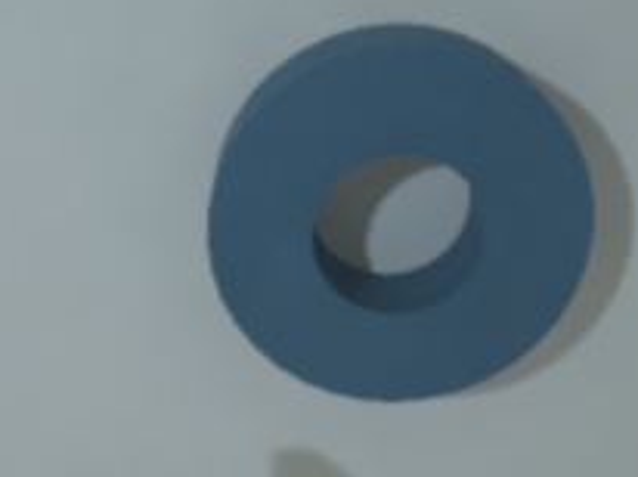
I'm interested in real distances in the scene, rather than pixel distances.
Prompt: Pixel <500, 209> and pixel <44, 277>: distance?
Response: That's roughly 0.095 metres.

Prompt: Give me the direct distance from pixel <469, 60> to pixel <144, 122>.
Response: Around 0.065 metres, point to point.

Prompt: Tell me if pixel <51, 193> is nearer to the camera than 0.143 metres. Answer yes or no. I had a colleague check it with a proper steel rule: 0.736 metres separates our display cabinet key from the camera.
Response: No.

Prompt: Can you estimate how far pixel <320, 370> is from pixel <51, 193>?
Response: 0.065 metres or so.

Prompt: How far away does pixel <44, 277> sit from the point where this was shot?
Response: It's 0.219 metres away.

